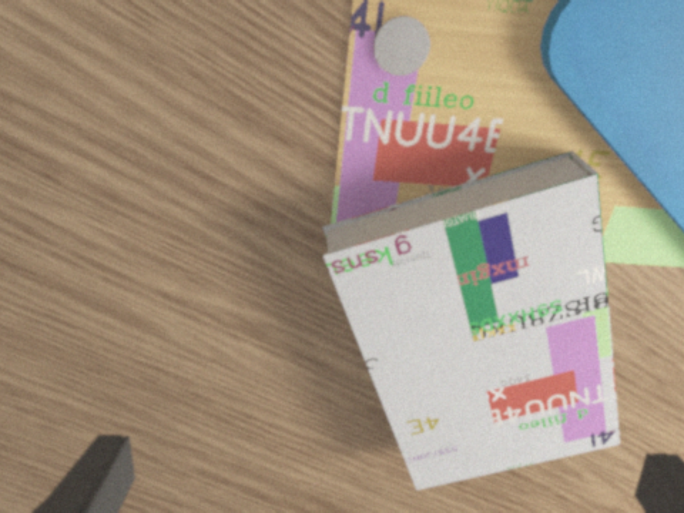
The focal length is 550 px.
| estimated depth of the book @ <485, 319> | 264mm |
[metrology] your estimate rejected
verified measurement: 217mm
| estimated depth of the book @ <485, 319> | 217mm |
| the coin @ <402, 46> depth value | 182mm |
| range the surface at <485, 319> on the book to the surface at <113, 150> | 156mm |
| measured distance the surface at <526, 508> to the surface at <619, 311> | 144mm |
